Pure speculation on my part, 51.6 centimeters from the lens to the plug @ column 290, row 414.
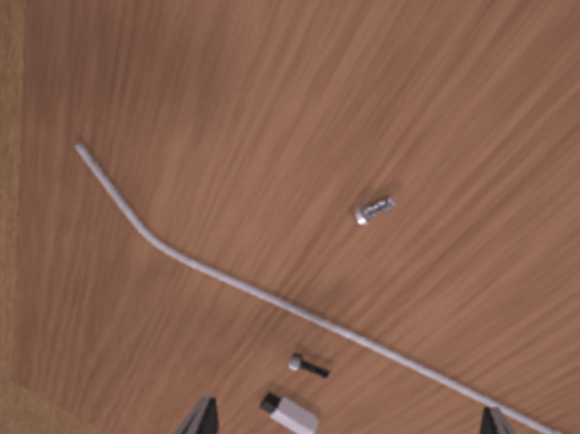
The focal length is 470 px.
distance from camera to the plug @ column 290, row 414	38.2 centimeters
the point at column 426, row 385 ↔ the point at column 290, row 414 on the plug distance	12.4 centimeters
